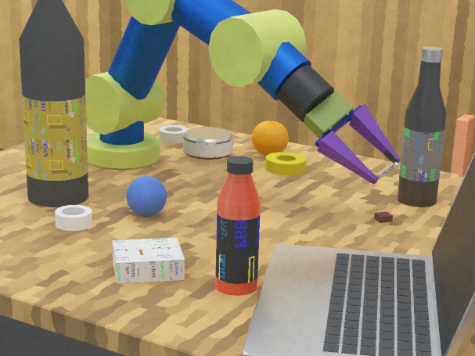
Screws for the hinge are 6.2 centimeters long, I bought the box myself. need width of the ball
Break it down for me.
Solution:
Distance ≈ 134.9 cm
Edge pixels: (132, 182), (159, 209)
Span in the image = √((159 - 132)² + (209 - 182)²) = 38 px
Focal length ≈ 970 px
True span = distance × span in the image / focal length = 134.9 × 38 / 970 = 5.3 cm
